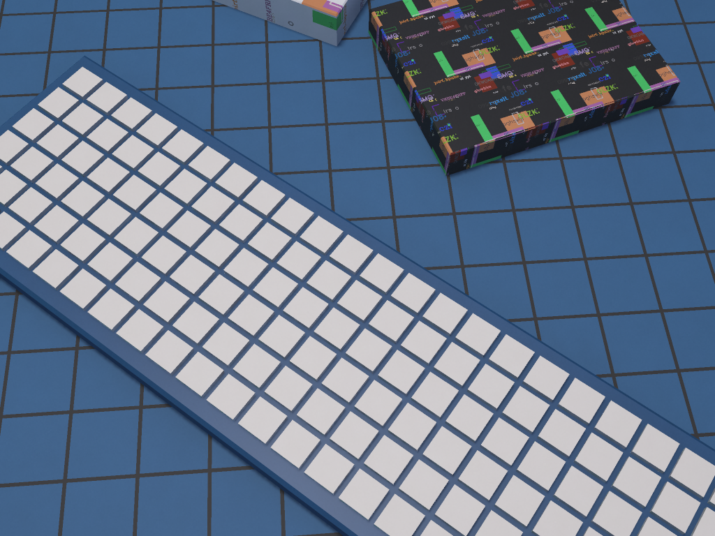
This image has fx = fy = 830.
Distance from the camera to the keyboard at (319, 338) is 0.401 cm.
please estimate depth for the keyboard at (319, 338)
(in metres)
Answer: Roughly 0.401 m. The 0.401 cm figure must have the wrong number or unit.
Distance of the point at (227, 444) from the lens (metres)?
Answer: The depth is 0.377 m.
